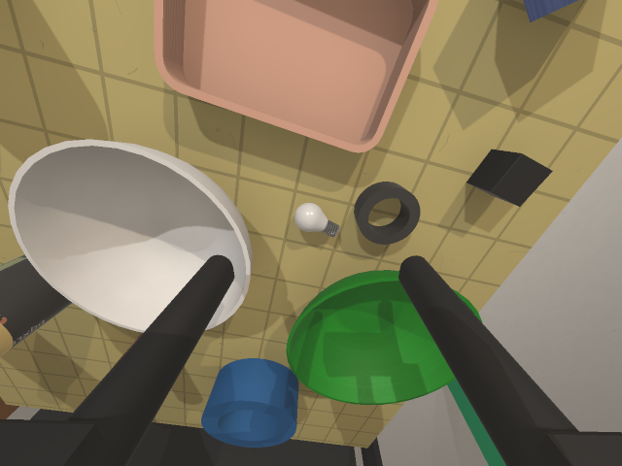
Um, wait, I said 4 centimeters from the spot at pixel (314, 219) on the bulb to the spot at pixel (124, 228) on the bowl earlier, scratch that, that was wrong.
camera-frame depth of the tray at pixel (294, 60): 14 centimeters
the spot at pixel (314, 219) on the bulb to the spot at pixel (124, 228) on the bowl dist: 16 centimeters
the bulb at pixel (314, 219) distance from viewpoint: 17 centimeters
